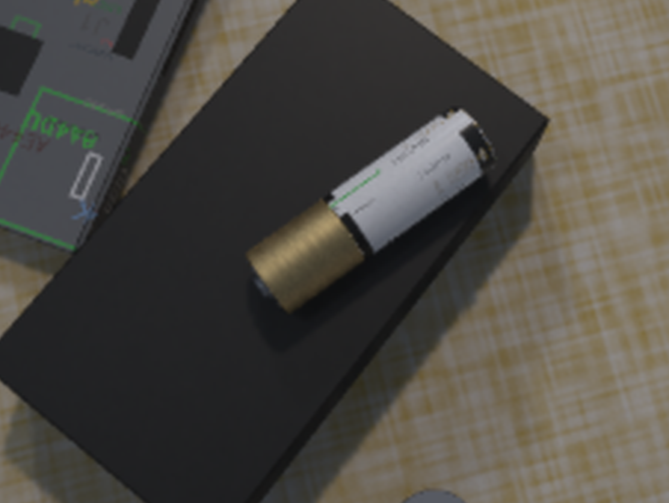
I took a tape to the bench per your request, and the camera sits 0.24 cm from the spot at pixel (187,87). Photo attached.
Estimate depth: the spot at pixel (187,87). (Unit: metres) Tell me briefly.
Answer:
That 0.24 cm doesn't fit this picture. I'd estimate 0.238 m.
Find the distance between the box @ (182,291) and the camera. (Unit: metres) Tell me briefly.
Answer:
The box @ (182,291) sits about 0.203 m away.
